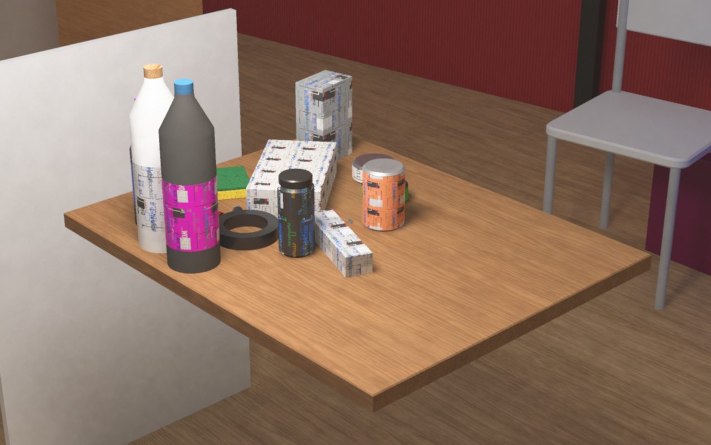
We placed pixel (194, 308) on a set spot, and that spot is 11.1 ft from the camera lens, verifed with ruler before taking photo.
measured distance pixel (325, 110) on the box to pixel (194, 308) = 2.9 ft
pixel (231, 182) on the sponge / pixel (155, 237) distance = 1 ft
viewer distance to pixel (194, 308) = 11.1 ft
